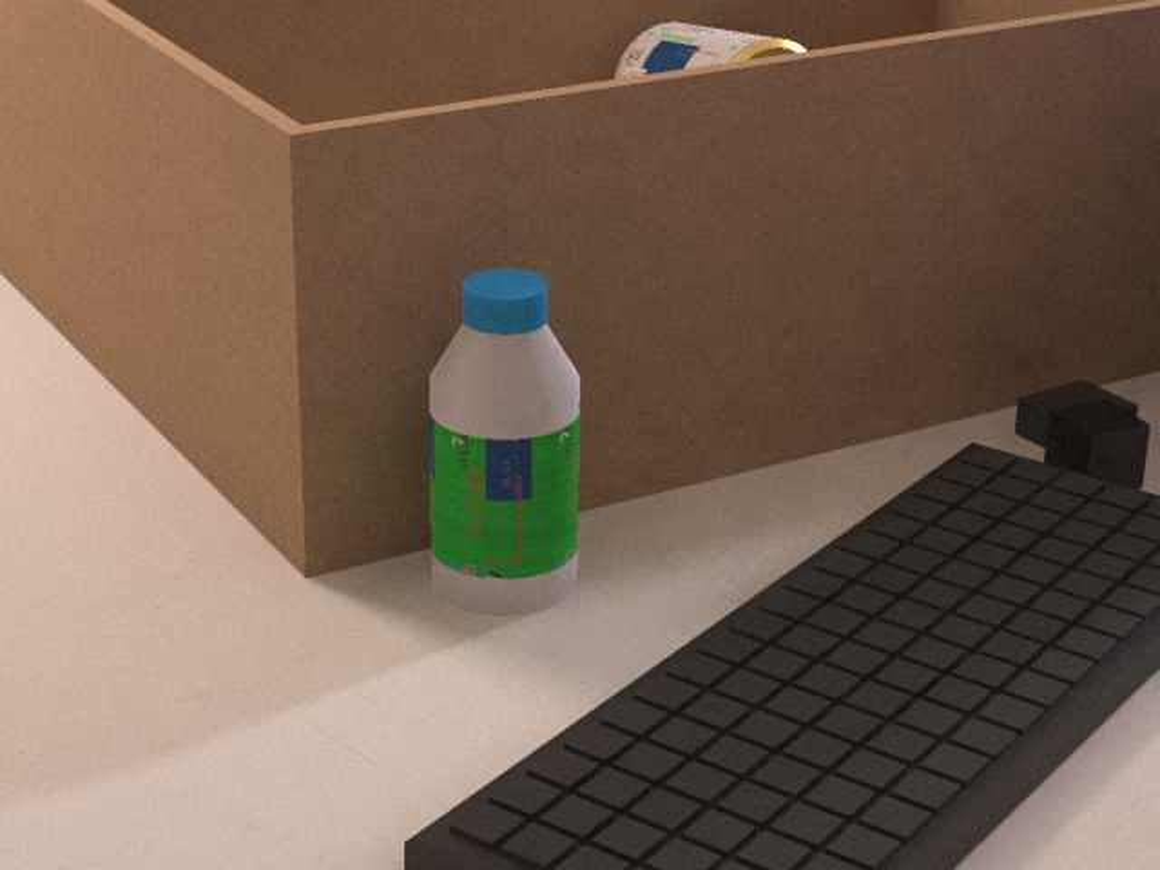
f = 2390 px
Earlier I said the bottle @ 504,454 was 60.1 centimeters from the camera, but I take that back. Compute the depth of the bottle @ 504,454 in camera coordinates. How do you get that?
Actual size ≈ 12.3 cm
Edge pixels: (504, 270), (504, 615)
Size in the image = 615 - 270 = 345 px
Depth = focal length * actual size / size in the image = 2390 * 12.3 / 345 = 85.2 cm
